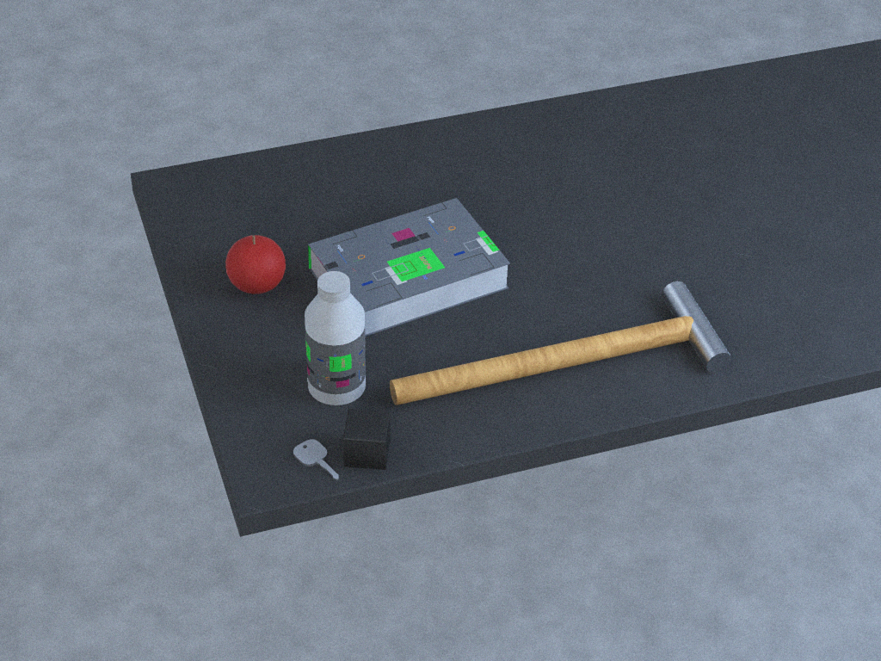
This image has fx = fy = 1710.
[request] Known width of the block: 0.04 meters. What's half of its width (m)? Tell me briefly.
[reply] That would be 0.02 meters.
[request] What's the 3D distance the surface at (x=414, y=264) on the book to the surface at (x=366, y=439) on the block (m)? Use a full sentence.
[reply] The direct distance between the surface at (x=414, y=264) on the book and the surface at (x=366, y=439) on the block works out to 0.24 meters.
